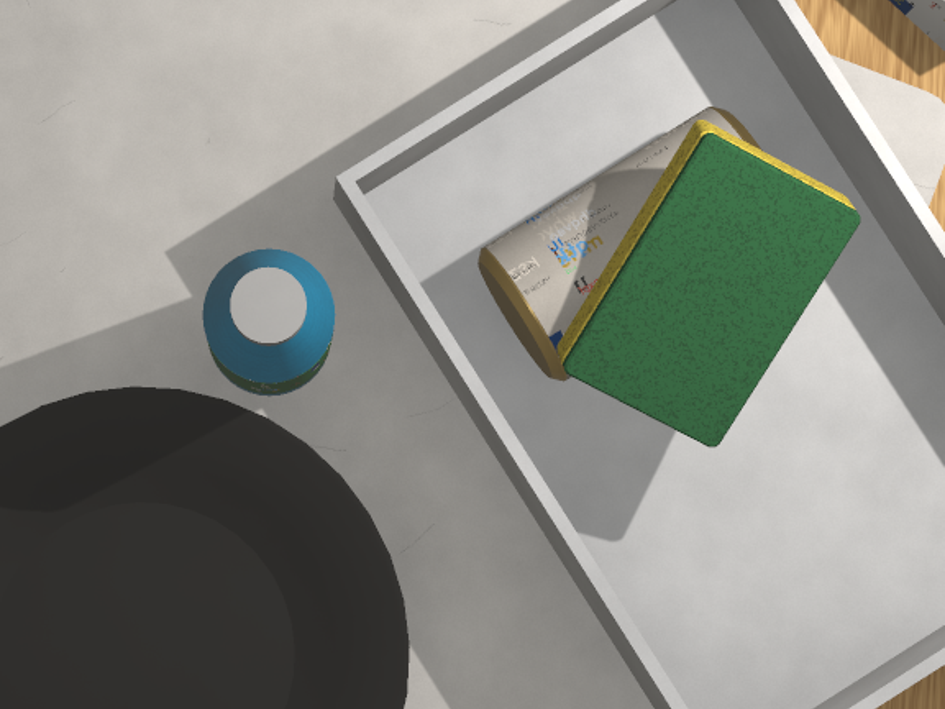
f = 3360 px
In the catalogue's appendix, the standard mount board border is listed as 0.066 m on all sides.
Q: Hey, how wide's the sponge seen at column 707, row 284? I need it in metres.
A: 0.08
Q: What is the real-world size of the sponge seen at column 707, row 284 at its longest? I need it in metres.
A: 0.12
